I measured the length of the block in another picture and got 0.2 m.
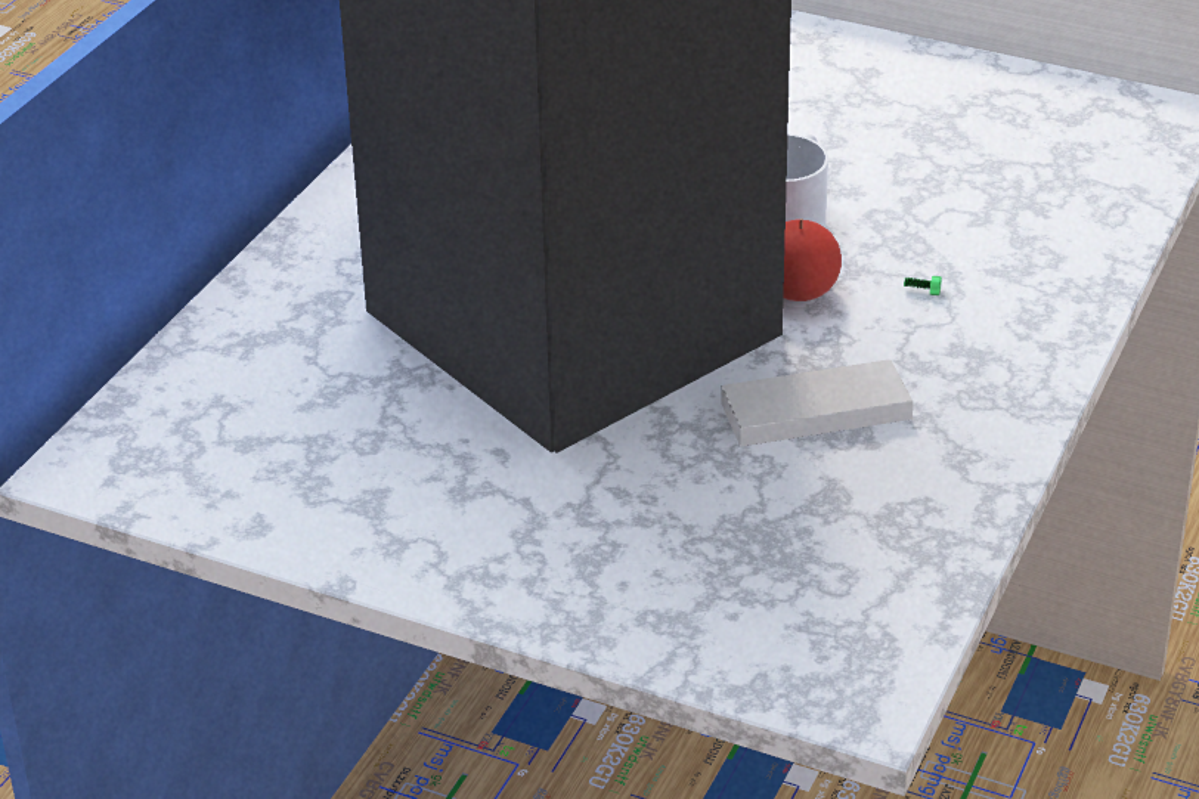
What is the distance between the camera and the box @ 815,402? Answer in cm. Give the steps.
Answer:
True span: about 16.5 cm
Endpoints: (728, 416), (905, 388)
Span in pixels = sqrt((905 - 728)^2 + (416 - 388)^2) = 179 px
Focal length: about 2560 px
Depth = focal length * true span / span in pixels = 2560 * 16.5 / 179 = 236.0 cm
